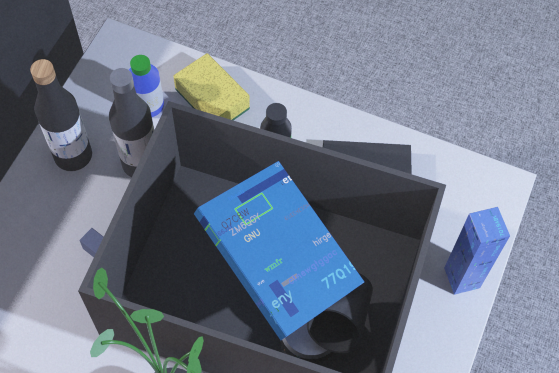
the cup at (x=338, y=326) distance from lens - 1262 millimeters
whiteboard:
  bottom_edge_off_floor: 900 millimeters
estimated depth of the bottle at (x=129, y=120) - 1278 millimeters
